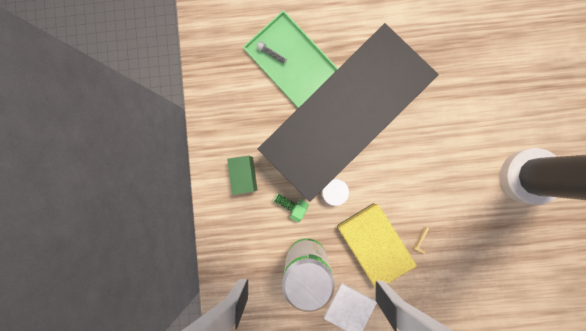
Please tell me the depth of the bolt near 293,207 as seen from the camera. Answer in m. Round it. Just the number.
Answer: 0.45
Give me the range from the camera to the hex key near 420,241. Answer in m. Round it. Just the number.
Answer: 0.46
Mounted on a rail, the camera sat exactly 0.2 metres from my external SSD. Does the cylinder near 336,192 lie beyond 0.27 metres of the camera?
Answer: yes
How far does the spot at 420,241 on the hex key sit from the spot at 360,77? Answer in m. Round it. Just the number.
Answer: 0.28
